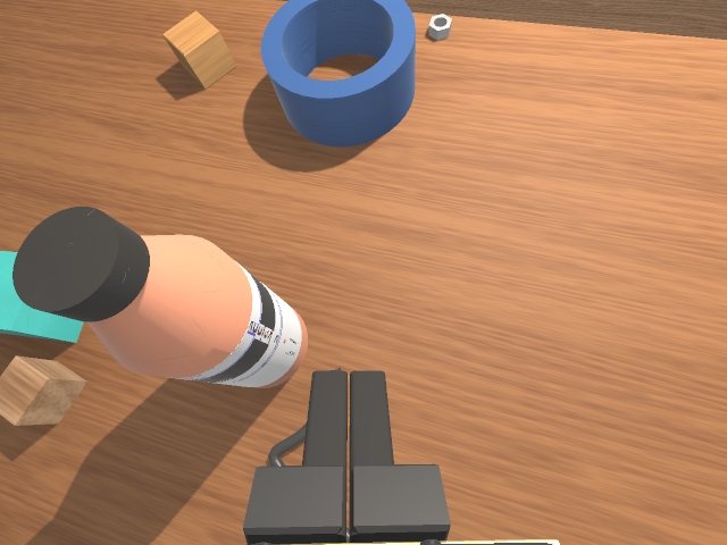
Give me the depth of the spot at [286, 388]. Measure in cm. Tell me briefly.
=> Depth: 23.3 cm.
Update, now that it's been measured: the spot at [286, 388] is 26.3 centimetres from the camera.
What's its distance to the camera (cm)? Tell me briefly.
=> The depth is 26.3 cm.
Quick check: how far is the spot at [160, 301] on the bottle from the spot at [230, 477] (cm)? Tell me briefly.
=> I get 16.8 cm.
